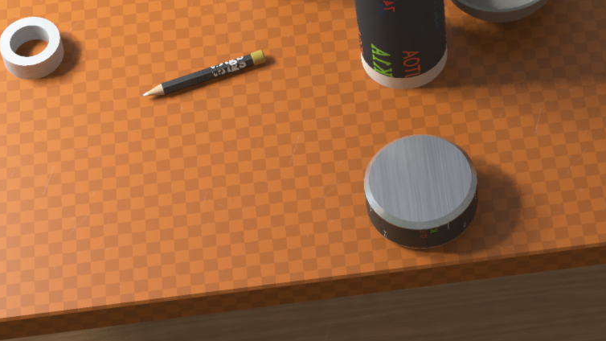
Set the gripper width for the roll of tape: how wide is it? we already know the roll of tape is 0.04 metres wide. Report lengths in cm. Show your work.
Actual size = 4.0 cm (given)
No estimate is needed, so the answer is 4.0 cm.
